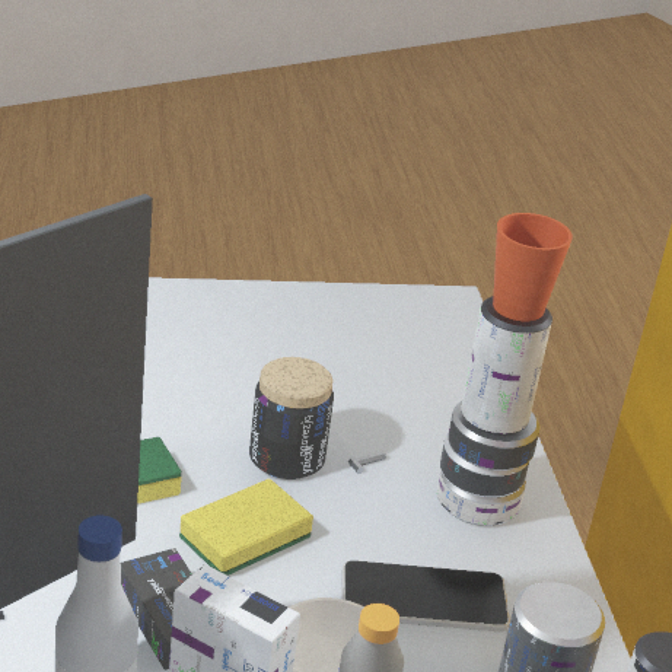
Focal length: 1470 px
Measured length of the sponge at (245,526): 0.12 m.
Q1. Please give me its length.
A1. 0.12 m

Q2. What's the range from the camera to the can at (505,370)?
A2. ~1.46 m

